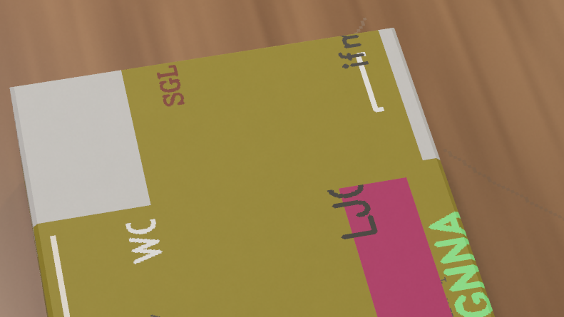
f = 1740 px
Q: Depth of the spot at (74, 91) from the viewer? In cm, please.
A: 31cm
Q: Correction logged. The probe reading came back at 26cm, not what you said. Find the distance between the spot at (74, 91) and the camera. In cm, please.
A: 26cm
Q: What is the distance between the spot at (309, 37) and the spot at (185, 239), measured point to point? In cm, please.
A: 6.6cm
